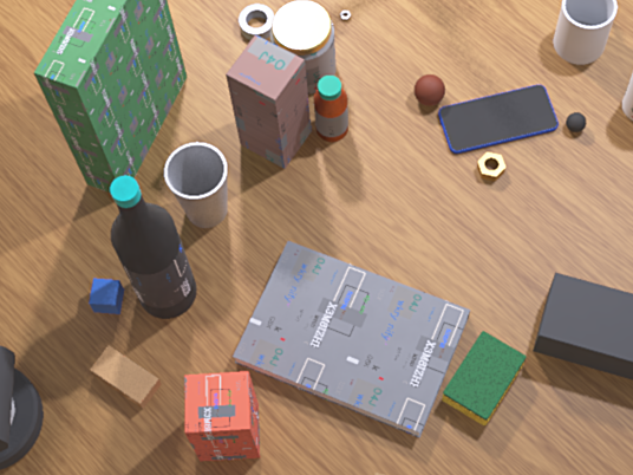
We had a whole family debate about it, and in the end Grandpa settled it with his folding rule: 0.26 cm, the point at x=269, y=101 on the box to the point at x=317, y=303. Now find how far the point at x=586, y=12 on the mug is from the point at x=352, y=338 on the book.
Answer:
Around 0.57m, point to point.
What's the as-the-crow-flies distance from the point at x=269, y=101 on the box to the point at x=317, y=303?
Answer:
I think there's been a mix-up: it looks like 0.26m, not 0.26 cm.
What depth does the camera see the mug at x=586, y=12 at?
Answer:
It's 1.68m away.
